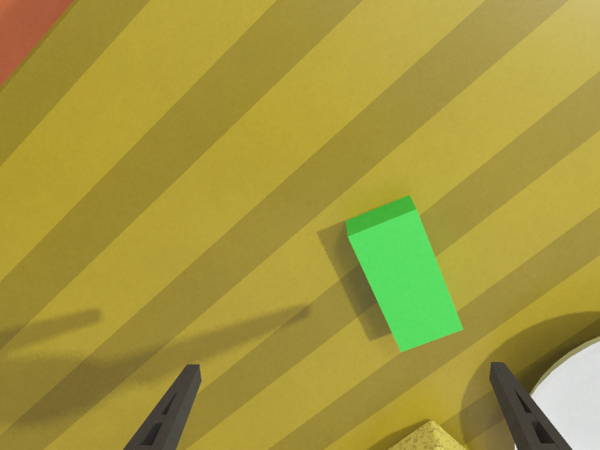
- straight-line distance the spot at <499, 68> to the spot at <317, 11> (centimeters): 8
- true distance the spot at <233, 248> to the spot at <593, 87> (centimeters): 17
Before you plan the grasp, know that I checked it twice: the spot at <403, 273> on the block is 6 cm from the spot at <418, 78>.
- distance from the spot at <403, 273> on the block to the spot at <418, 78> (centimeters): 6
